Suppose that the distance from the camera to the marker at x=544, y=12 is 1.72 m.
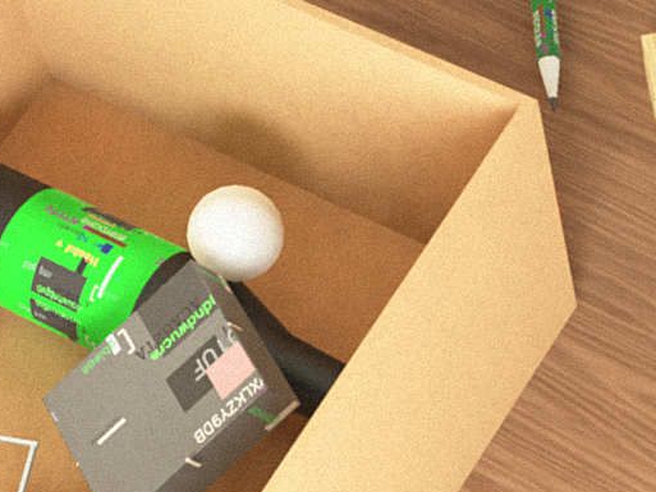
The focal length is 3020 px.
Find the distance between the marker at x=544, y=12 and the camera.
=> 1.72 m
